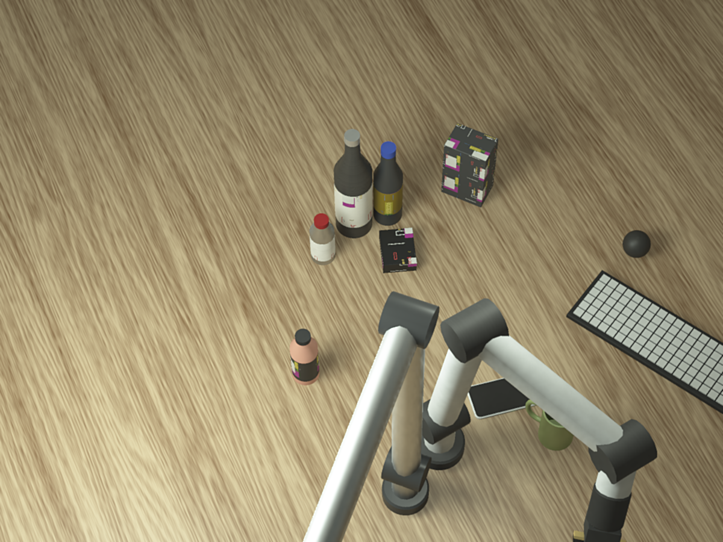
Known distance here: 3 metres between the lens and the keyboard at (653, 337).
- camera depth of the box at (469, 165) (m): 3.08
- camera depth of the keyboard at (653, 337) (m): 3
